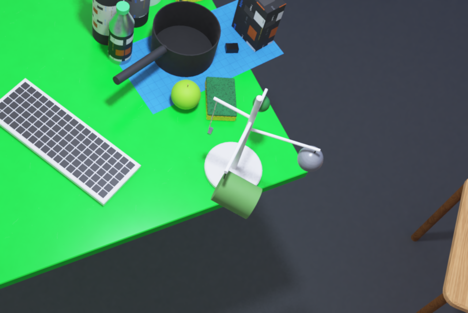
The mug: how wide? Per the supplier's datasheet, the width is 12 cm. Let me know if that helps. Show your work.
True size ≈ 12.0 cm, as given
So the width is 12.0 cm.
